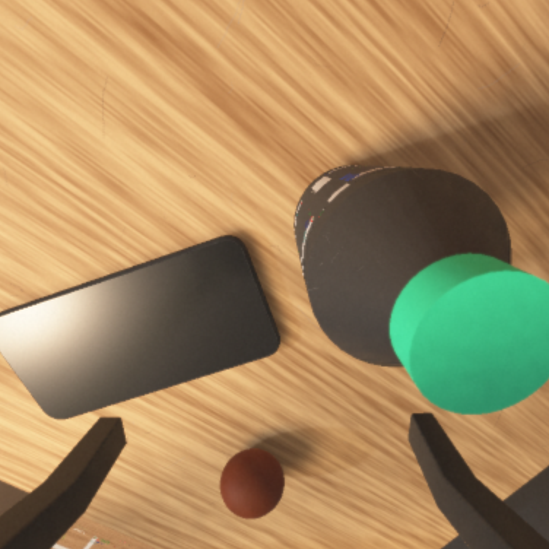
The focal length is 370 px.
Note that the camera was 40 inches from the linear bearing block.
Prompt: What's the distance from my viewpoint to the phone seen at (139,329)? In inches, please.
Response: ~8.6 inches.

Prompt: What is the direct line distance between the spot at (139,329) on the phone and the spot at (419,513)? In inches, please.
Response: ~10.1 inches.

